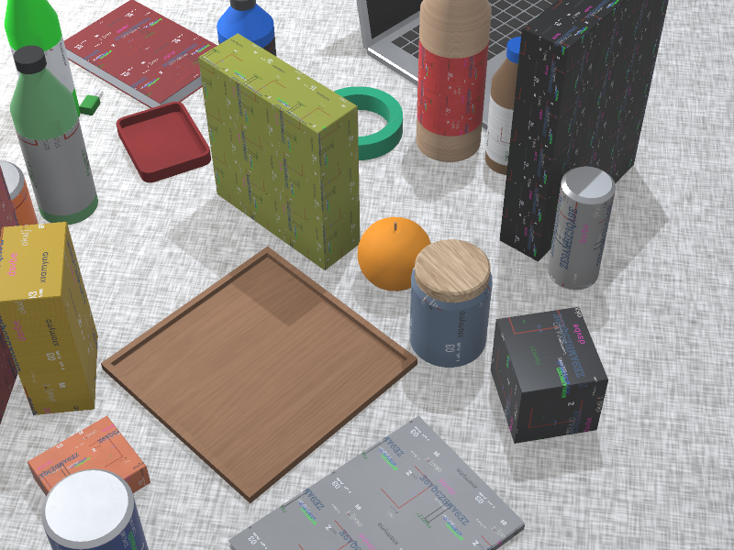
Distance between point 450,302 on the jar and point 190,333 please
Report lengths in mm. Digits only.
278
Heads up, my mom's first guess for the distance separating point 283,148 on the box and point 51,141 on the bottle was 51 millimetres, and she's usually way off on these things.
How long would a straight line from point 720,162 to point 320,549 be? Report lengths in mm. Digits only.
675
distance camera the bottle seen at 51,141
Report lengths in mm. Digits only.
1251
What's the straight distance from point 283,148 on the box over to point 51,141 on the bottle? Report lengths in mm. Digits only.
246
